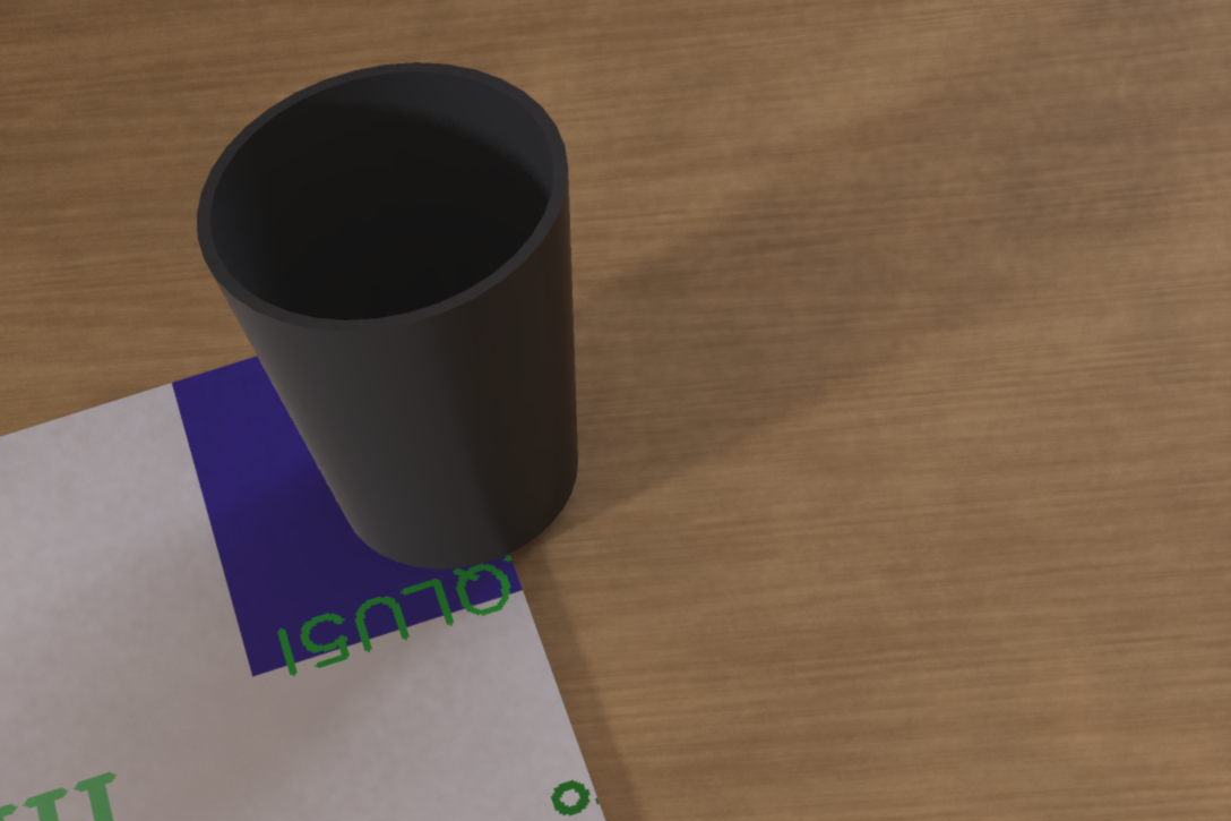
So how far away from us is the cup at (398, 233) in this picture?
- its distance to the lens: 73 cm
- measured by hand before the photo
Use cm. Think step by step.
Distance = 73.0 cm, as given
So the depth is 73.0 cm.
